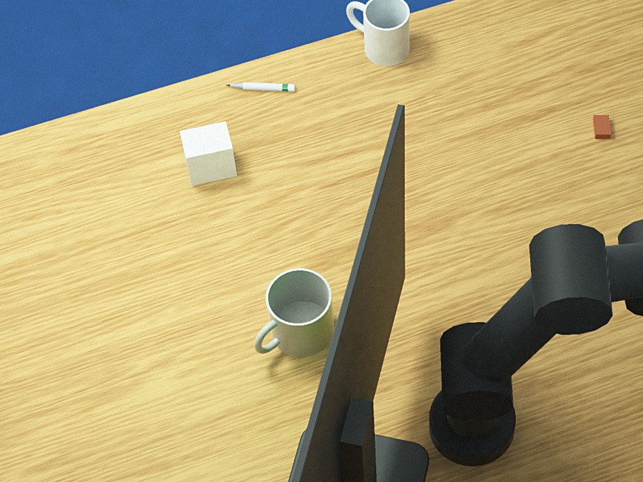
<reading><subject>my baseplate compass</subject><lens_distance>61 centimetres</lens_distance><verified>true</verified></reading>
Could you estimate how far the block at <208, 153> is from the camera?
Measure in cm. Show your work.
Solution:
Real size ≈ 6.5 cm
Edge pixels: (186, 158), (232, 148)
Size in the image = √((232 − 186)² + (158 − 148)²) = 47 px
Focal length ≈ 1550 px
Depth = focal length × real size / size in the image = 1550 × 6.5 / 47 = 214.4 cm
